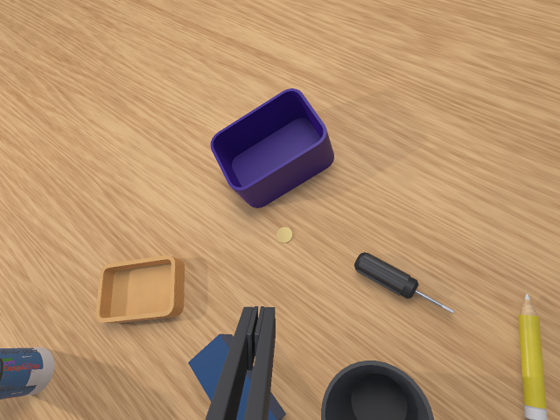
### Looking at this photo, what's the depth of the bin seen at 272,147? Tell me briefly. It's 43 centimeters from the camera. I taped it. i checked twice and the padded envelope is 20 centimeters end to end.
It's 43 centimeters, as stated.

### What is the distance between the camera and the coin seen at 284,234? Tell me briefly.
The camera is 39 centimeters from the coin seen at 284,234.

